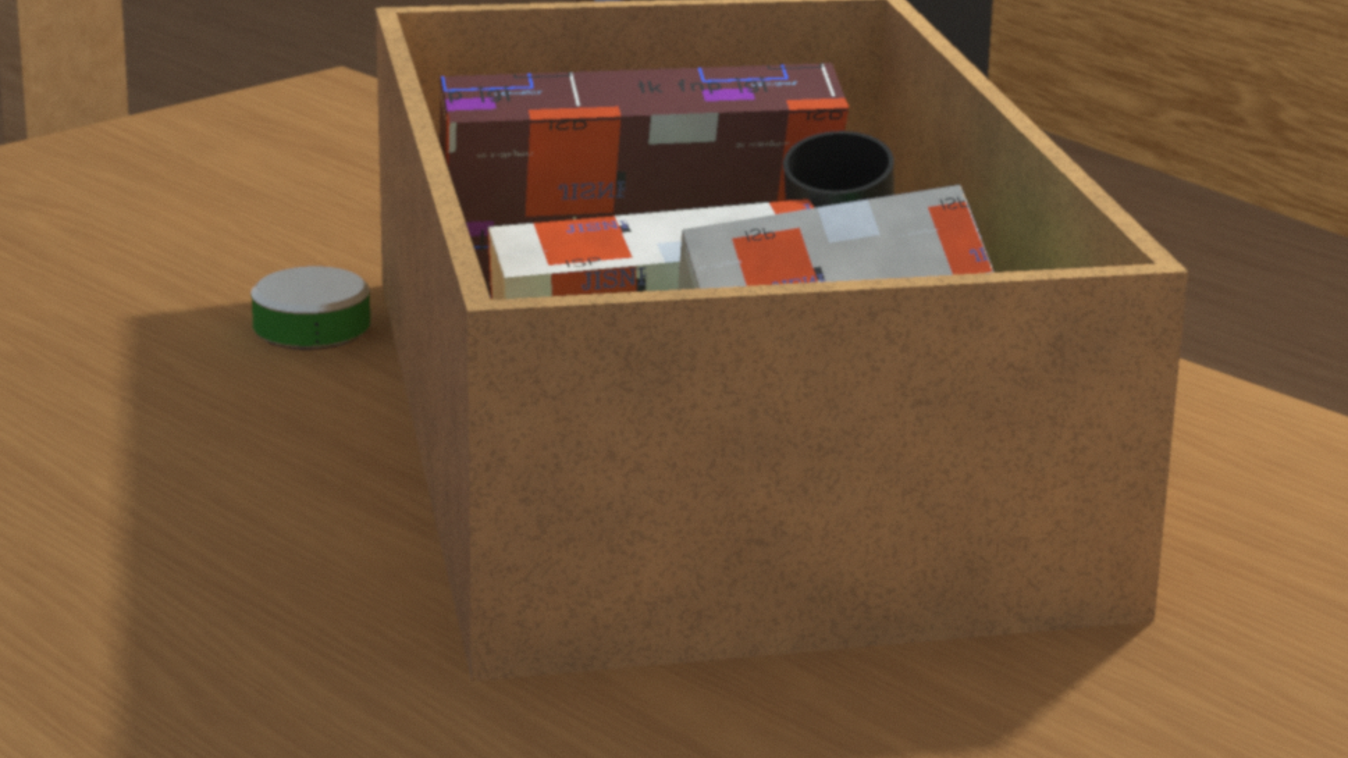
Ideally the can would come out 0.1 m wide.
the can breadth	0.08 m
